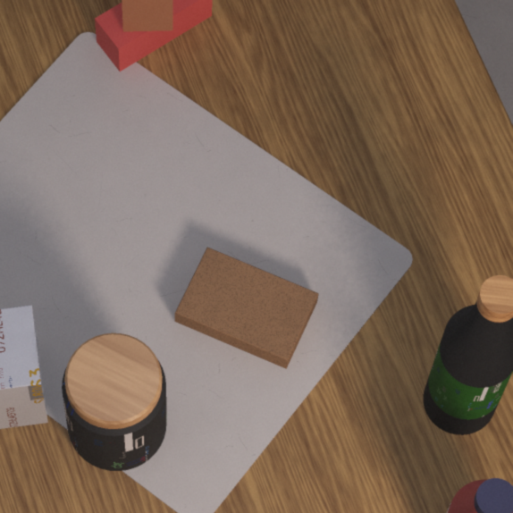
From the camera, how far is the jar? In camera coordinates, the jar has a depth of 155 cm.
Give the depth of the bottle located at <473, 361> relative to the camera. The camera sees the bottle located at <473, 361> at a depth of 153 cm.
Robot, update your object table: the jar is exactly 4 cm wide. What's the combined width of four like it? It works out to 16 cm.
